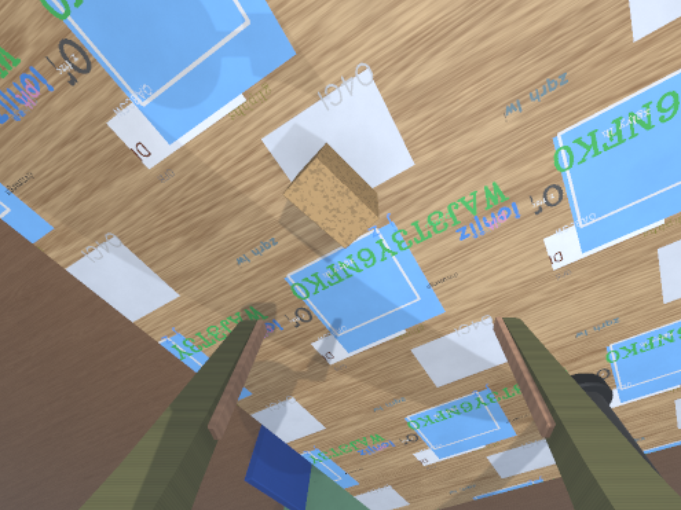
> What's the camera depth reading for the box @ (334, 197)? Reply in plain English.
The z-distance from the camera to the box @ (334, 197) is 25.2 cm.
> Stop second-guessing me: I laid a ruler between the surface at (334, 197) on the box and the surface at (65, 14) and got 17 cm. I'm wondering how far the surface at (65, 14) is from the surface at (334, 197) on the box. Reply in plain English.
Straight-line distance, the surface at (334, 197) on the box to the surface at (65, 14): 17 cm.
